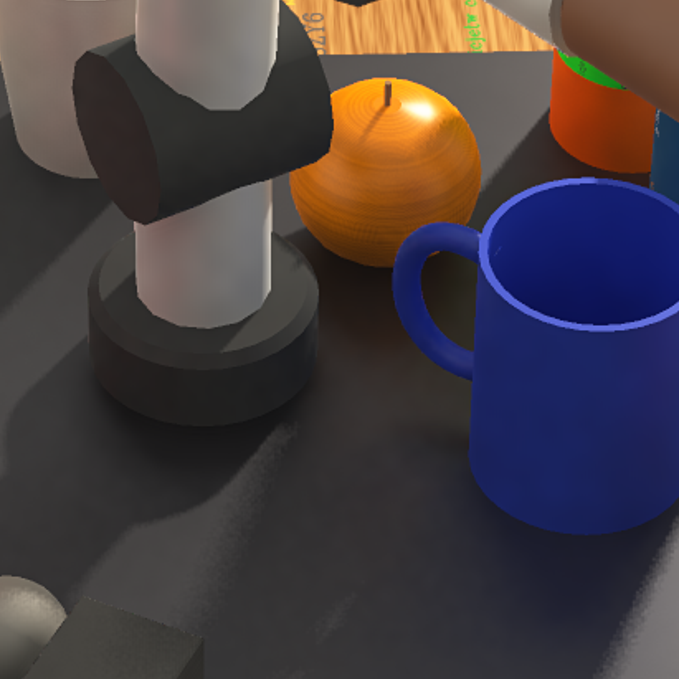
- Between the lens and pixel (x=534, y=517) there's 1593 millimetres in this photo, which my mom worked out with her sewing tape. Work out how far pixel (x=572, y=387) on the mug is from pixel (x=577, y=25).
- I get 361 millimetres.
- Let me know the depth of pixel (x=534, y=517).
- The answer is 1593 millimetres.
